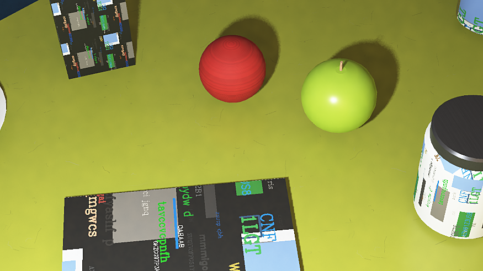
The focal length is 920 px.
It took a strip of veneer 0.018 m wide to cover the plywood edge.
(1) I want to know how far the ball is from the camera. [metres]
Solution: 0.883 m.
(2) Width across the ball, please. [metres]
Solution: 0.065 m.
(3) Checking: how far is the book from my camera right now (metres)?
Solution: 0.804 m.
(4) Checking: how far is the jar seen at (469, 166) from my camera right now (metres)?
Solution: 0.744 m.
